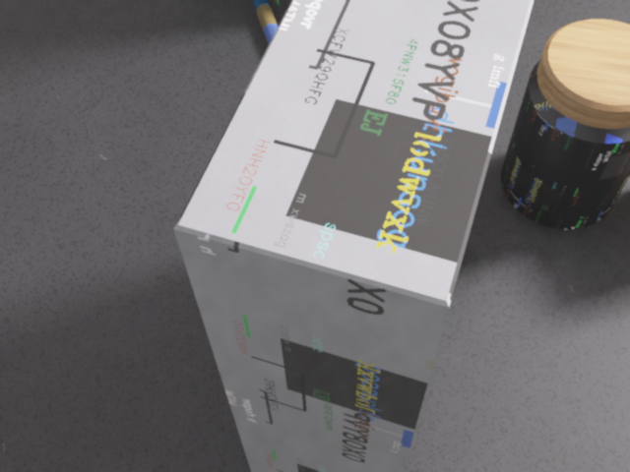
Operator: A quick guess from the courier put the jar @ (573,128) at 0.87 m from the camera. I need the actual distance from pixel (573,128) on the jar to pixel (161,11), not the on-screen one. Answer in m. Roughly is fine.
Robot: approx. 0.29 m
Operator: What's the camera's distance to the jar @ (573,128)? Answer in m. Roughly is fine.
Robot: approx. 0.34 m
